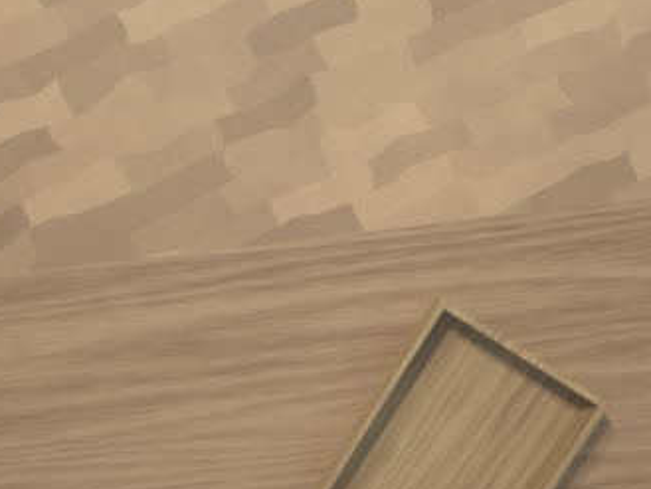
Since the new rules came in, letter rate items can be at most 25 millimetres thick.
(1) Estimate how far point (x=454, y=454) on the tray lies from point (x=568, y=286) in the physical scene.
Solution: about 108 millimetres
